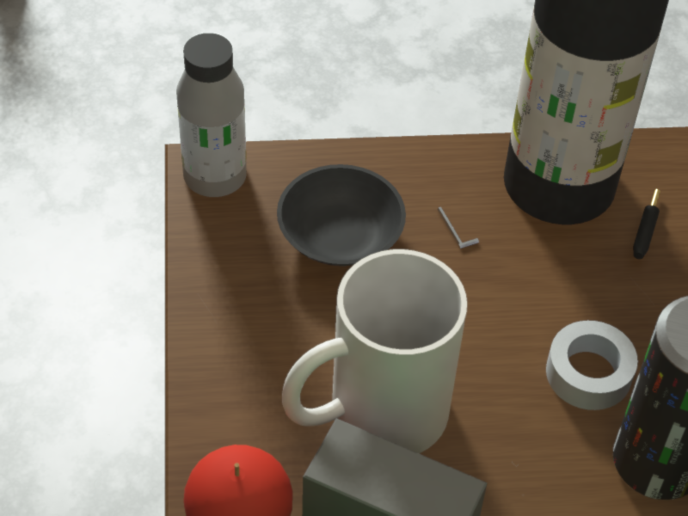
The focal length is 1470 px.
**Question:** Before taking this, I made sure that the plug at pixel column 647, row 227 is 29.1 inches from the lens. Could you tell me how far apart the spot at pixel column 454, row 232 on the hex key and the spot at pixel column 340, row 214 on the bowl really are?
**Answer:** 2.3 inches

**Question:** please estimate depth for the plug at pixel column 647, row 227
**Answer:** 29.1 inches

